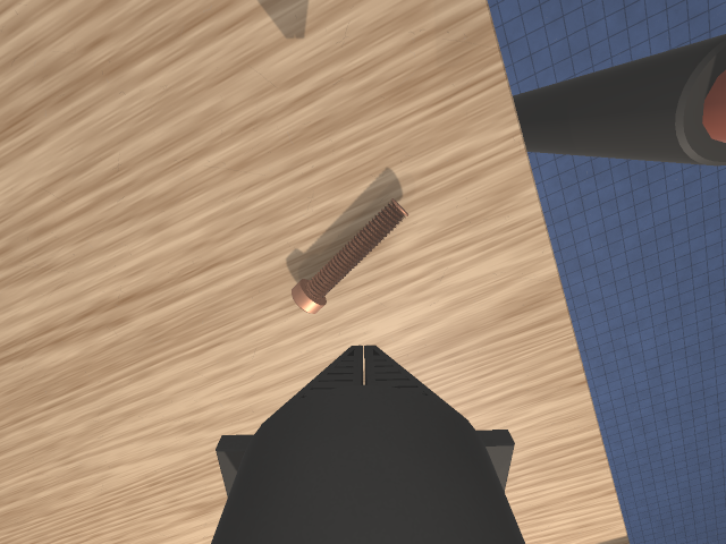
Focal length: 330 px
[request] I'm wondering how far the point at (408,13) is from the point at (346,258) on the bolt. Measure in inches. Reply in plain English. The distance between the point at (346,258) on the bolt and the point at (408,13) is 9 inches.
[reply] Going straight from the point at (346,258) on the bolt to the point at (408,13) covers 9 inches.
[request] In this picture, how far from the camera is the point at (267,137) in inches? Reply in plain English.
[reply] The point at (267,137) is at a depth of 12.8 inches.
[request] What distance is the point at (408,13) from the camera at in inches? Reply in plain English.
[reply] The range from the camera to the point at (408,13) is 11.3 inches.
